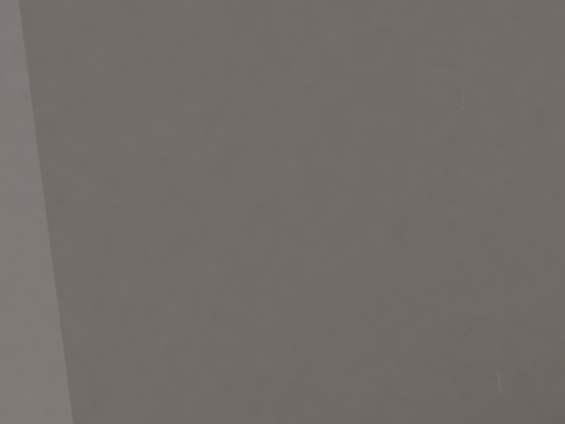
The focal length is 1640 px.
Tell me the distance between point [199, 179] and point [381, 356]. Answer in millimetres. They're about 88 mm apart.
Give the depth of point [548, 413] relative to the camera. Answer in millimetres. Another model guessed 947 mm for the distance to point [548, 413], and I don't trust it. The depth is 455 mm.
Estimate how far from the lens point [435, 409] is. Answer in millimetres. It's roughly 414 mm from the lens.
